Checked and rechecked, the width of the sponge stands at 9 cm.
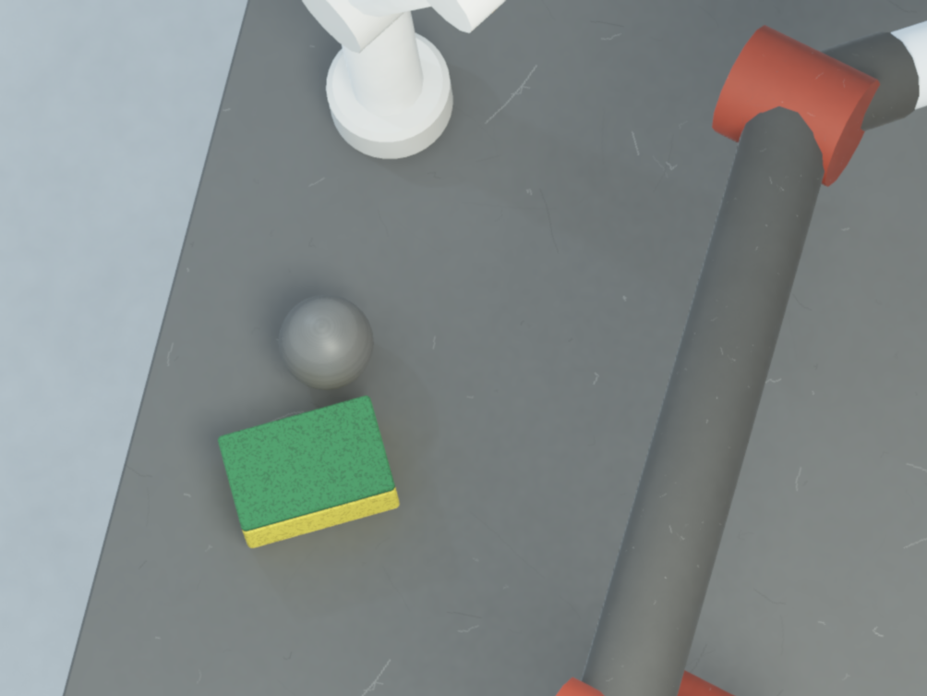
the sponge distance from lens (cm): 303
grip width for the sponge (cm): 9
